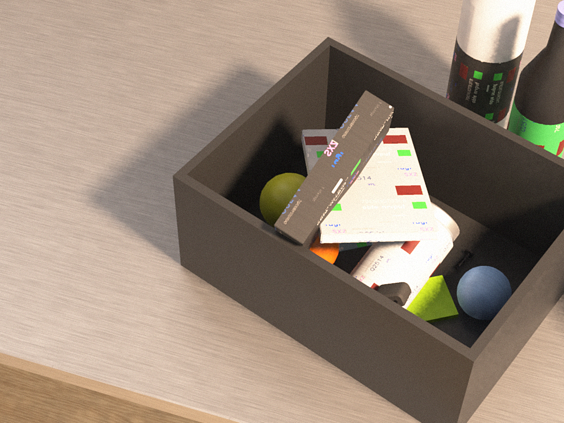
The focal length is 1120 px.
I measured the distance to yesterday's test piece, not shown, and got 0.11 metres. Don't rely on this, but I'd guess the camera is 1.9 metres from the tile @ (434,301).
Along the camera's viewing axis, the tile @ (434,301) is 1.4 metres out.
